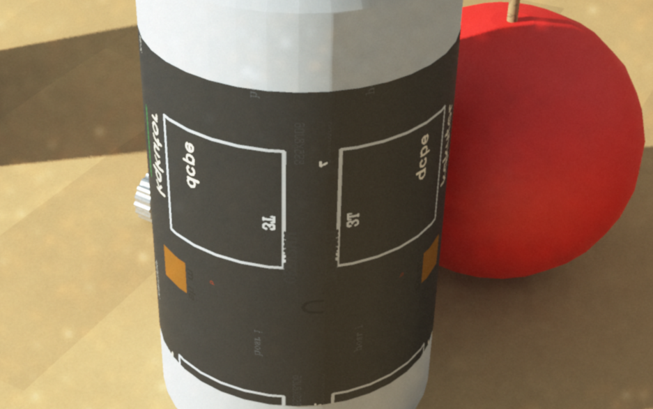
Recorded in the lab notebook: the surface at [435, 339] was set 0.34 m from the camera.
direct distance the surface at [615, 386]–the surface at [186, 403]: 0.115 m.
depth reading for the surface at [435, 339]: 0.34 m.
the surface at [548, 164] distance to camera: 0.317 m.
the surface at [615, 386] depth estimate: 0.326 m.
